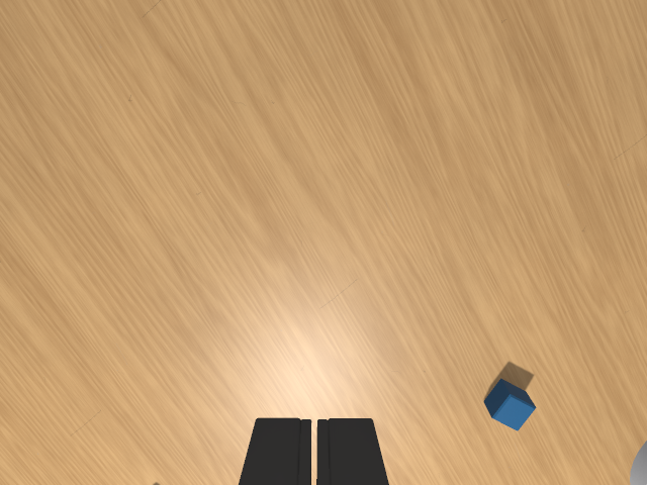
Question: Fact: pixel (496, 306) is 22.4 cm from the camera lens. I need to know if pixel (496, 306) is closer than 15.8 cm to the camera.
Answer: No.

